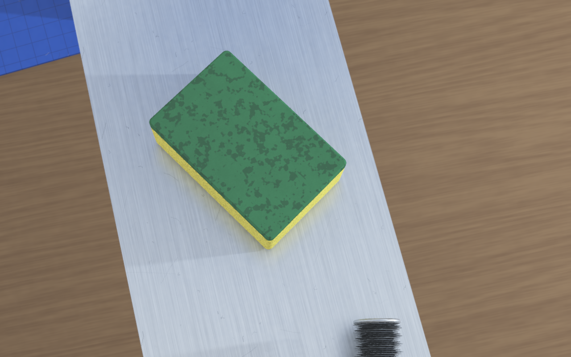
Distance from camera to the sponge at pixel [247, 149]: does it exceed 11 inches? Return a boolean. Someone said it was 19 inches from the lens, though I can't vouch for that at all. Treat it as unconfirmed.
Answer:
true
